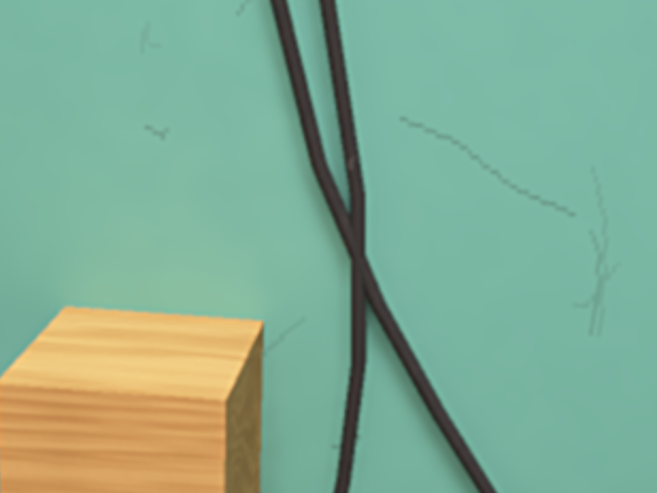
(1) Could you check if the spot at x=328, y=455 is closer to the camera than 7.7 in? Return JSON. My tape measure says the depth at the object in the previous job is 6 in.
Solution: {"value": false}
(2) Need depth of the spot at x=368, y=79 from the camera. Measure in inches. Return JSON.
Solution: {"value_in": 9.7}
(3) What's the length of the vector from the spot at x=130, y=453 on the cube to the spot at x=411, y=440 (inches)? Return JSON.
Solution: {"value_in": 2.4}
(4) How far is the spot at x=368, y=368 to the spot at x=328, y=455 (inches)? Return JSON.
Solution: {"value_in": 0.8}
